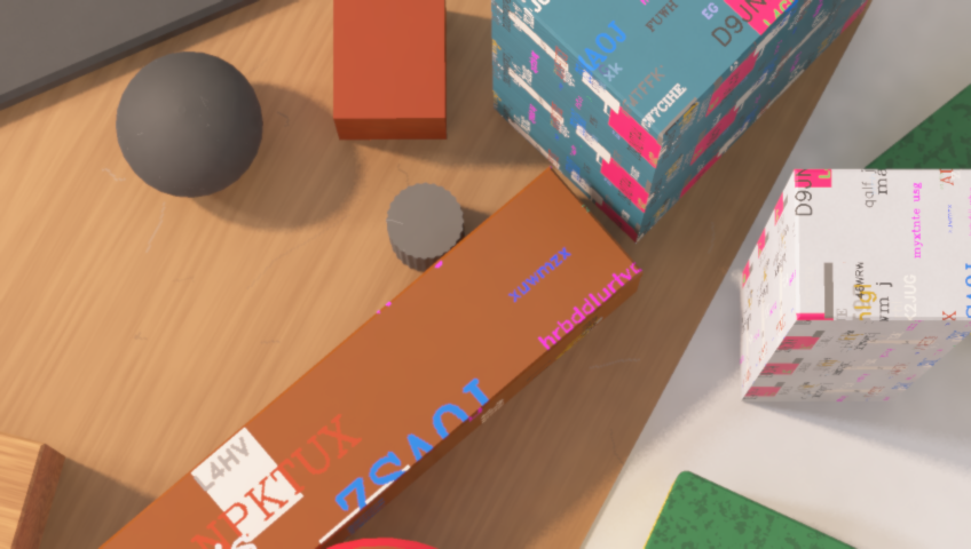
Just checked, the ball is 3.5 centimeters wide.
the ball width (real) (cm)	3.5
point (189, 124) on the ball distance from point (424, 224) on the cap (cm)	6.2
